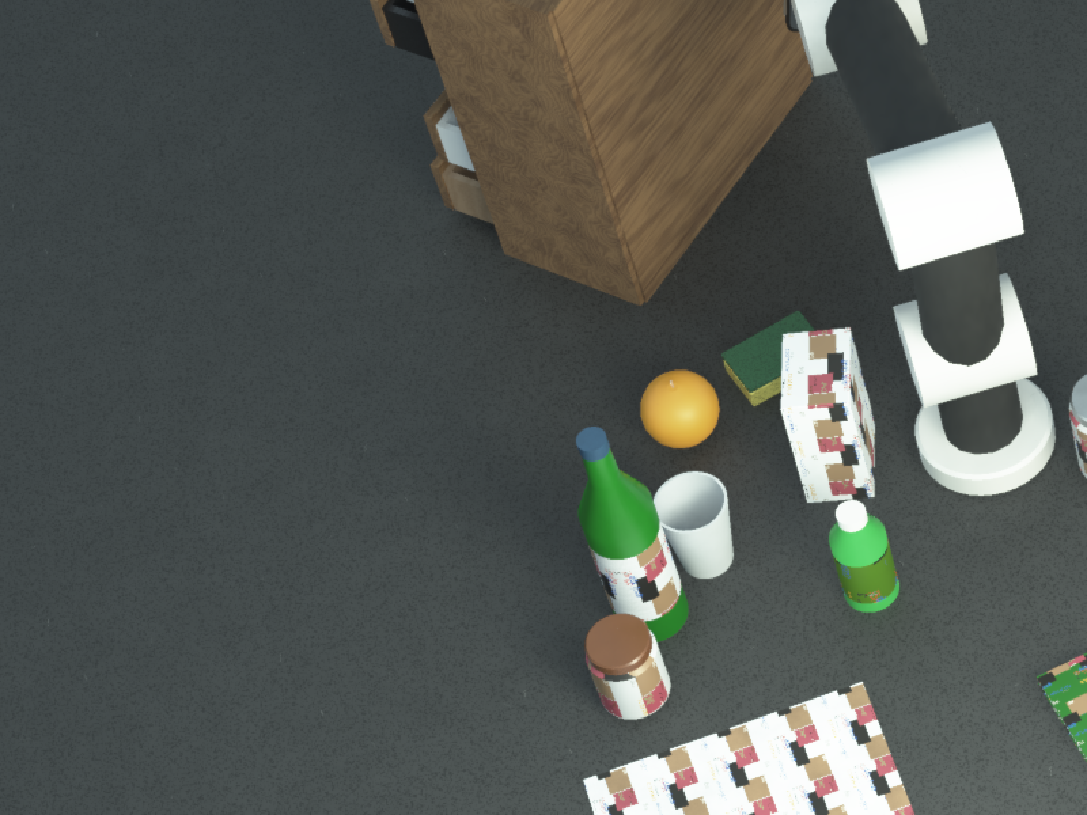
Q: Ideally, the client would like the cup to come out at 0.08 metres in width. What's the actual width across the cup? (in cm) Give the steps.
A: Depth ≈ 393.2 cm
Opposite edges: (666, 535), (728, 515)
Size in pixels = sqrt((728 - 666)^2 + (535 - 515)^2) = 65 px
Focal length ≈ 3870 px
True size = depth * size in pixels / focal length = 393.2 * 65 / 3870 = 6.6 cm
